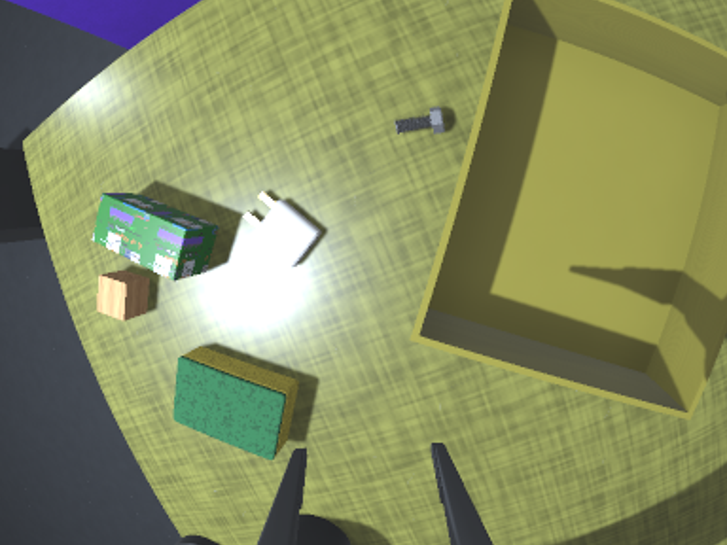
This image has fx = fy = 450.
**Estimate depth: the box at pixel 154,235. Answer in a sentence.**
The camera is separated from the box at pixel 154,235 by 13.7 in.

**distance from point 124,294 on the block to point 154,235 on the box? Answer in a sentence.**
Between point 124,294 on the block and point 154,235 on the box, the distance is 3.2 in.

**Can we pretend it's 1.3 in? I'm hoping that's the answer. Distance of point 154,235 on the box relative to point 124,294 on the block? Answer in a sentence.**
The vector from point 124,294 on the block to point 154,235 on the box has a length of 3.2 in.

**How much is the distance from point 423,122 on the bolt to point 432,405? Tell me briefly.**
Point 423,122 on the bolt and point 432,405 are 9.3 in apart.

